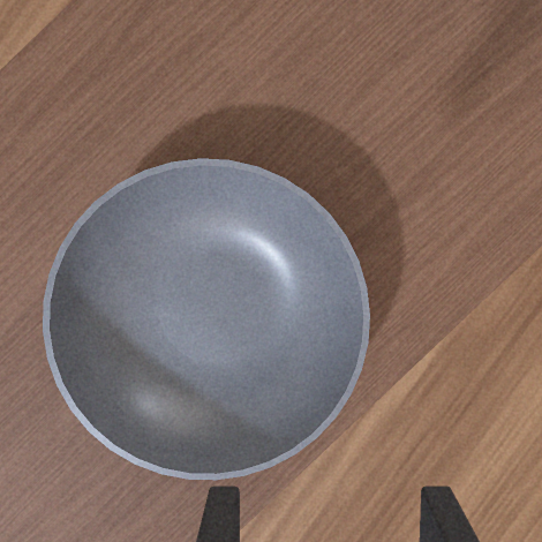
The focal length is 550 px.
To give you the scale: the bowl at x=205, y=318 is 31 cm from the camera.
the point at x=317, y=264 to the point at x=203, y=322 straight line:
7 cm.
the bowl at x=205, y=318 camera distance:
31 cm.
